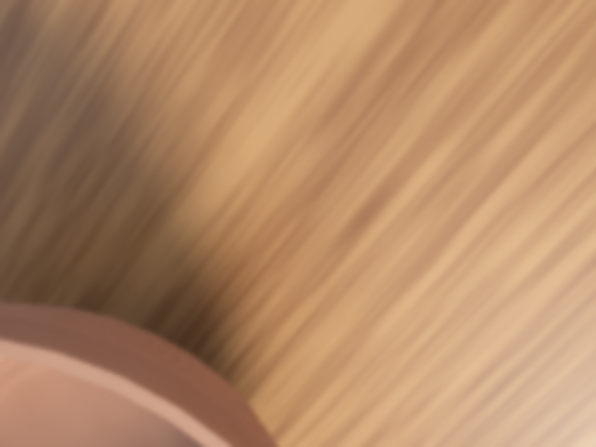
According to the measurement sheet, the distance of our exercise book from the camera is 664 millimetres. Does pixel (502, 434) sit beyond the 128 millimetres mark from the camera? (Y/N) Y
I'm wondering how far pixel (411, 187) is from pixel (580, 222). 34 millimetres
